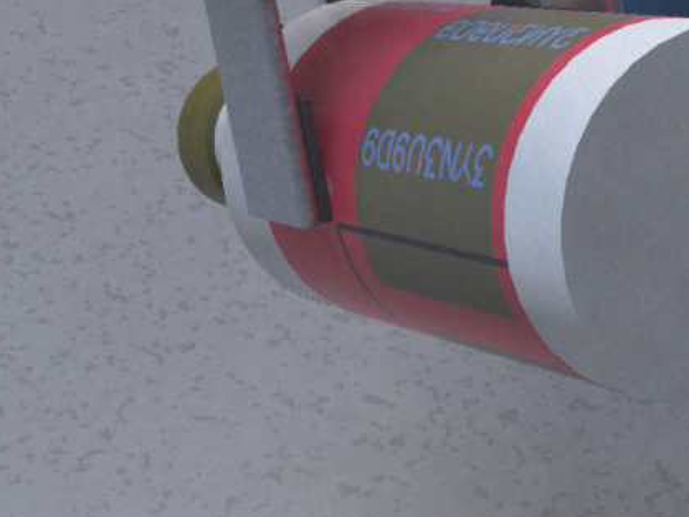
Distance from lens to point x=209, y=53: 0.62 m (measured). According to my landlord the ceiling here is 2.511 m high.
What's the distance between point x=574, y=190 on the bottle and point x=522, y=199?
around 0.009 m
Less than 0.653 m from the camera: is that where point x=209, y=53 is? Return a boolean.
true
